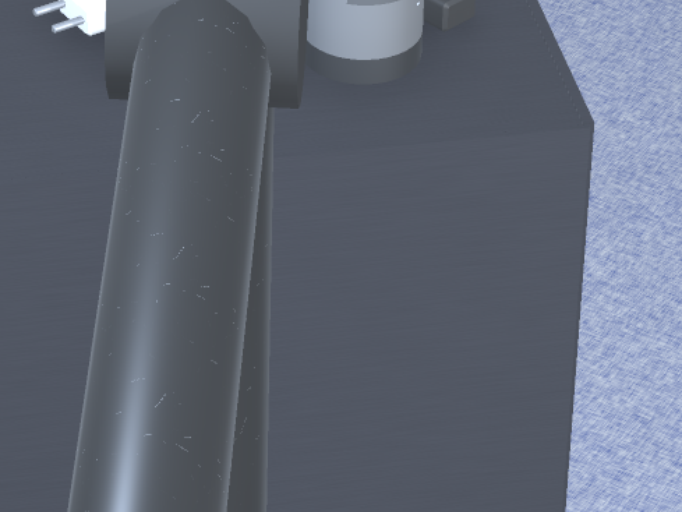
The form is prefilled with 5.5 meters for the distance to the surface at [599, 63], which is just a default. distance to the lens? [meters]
4.52
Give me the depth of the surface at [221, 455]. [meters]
1.53
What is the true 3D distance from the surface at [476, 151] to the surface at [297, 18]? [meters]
0.24
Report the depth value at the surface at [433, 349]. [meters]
2.02
